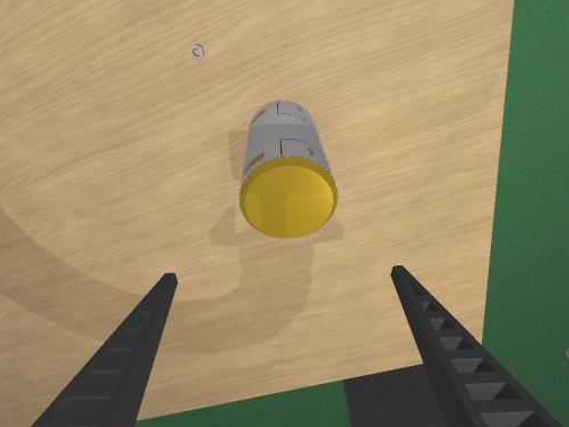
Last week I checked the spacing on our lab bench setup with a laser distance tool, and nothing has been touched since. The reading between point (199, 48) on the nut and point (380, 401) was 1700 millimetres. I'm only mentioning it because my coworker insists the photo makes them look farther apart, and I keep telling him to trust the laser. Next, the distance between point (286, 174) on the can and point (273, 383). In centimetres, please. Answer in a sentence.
The distance from point (286, 174) on the can to point (273, 383) is 53cm.
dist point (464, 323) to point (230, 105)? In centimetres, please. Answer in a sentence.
The straight-line distance between point (464, 323) and point (230, 105) is 47.4cm.
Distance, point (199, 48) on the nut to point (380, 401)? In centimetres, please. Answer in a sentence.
Measured point to point, point (199, 48) on the nut and point (380, 401) are 170cm apart.
